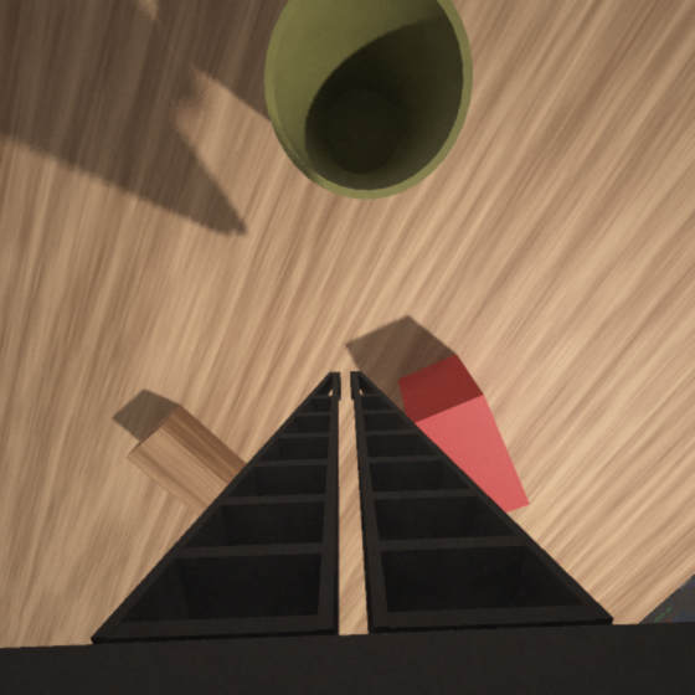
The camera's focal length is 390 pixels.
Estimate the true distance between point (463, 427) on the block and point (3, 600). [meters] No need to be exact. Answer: 0.44 metres
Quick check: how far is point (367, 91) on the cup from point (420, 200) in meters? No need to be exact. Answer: 0.06 metres
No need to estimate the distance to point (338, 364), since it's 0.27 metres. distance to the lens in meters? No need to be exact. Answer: 0.27 metres
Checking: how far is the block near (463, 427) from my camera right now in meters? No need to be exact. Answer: 0.22 metres
